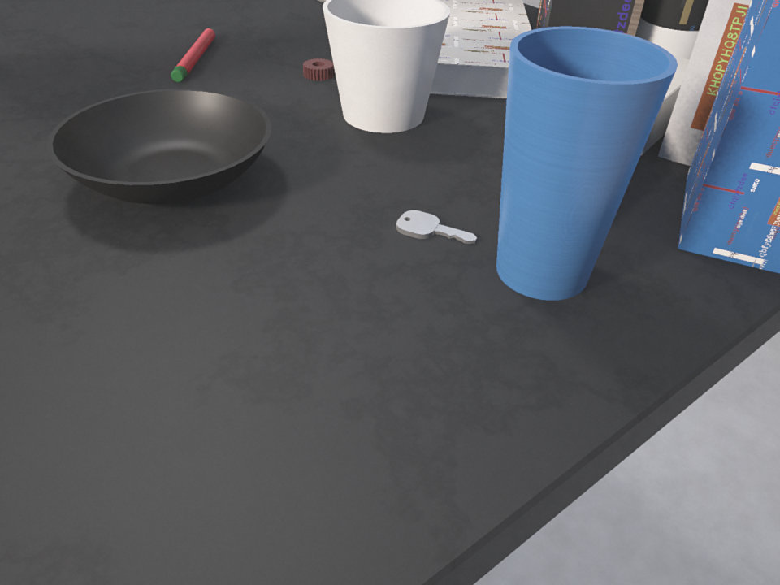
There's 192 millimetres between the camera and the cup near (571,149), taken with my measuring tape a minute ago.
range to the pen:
394 millimetres
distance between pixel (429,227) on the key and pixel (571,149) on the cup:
84 millimetres
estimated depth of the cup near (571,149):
192 millimetres
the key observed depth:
265 millimetres
